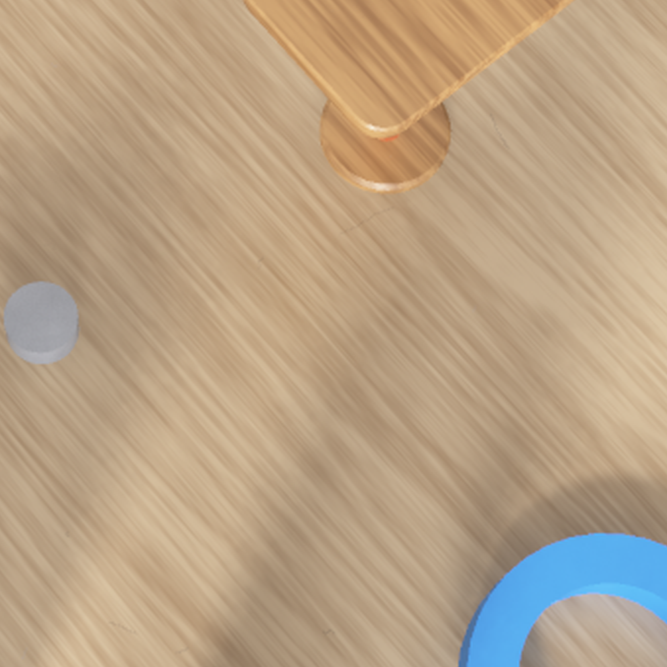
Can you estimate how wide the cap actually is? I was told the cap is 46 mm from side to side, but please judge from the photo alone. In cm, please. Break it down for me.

Distance from the camera ≈ 77.1 cm
Edges: (4, 322), (77, 322)
Span in the image = 77 - 4 = 73 px
Focal length ≈ 1880 px
Actual span = distance from the camera × span in the image / focal length = 77.1 × 73 / 1880 = 3.0 cm
